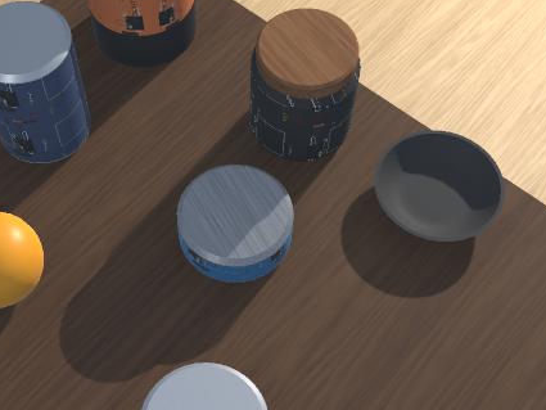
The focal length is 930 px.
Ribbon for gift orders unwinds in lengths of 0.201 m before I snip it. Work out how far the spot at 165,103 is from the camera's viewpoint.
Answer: 0.763 m
